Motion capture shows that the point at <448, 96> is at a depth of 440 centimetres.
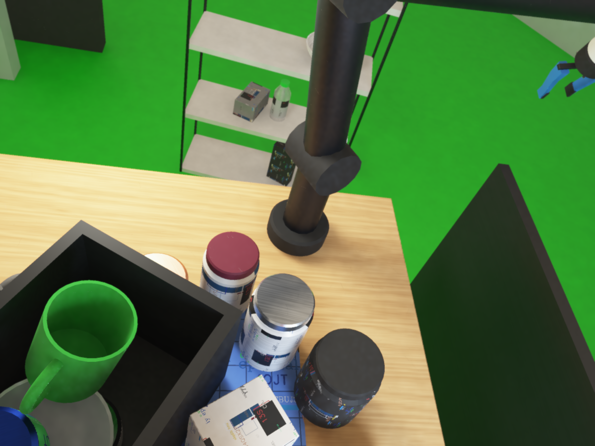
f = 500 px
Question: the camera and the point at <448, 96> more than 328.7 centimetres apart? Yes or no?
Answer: Yes

